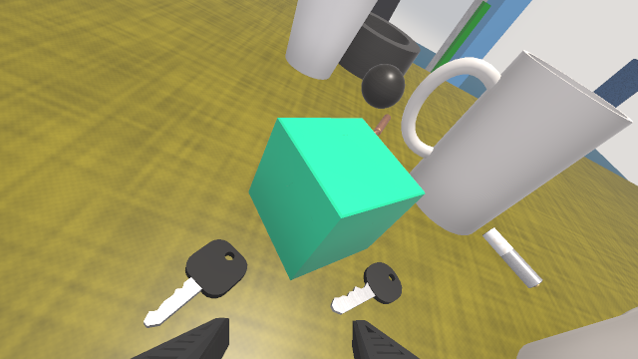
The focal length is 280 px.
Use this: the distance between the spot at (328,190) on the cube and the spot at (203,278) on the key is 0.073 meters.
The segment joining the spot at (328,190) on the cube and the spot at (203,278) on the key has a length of 0.073 meters.
